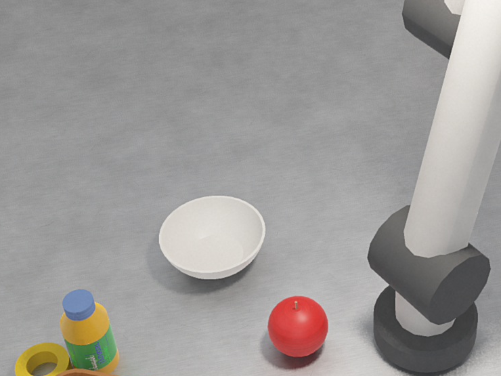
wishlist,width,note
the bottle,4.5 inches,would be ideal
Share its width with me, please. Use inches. 1.8 inches
